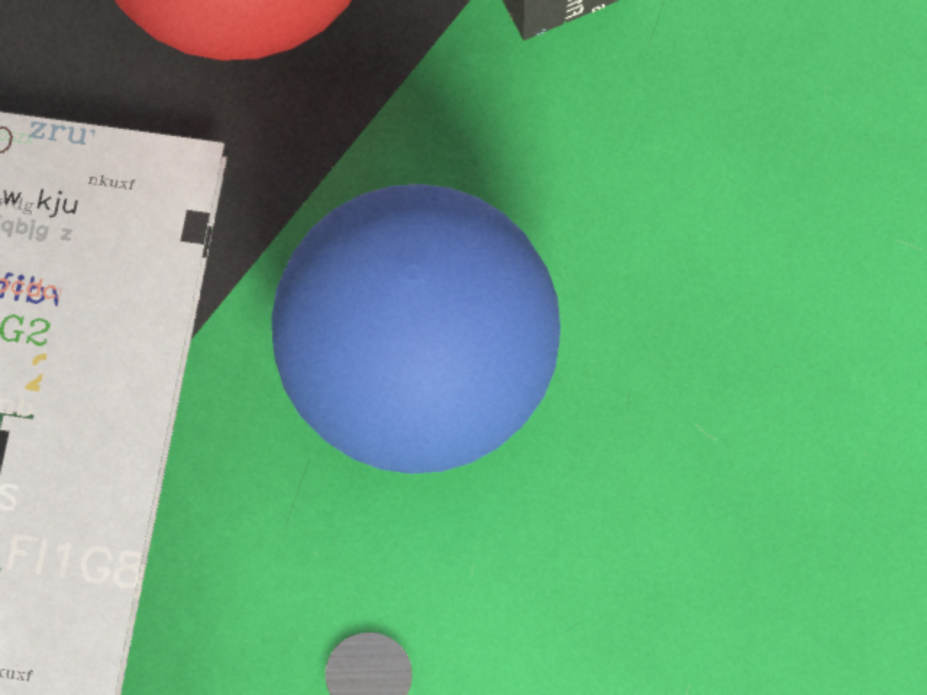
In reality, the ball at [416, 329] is 7 cm wide.
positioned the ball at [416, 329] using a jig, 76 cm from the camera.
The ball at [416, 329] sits 76 cm from the camera.
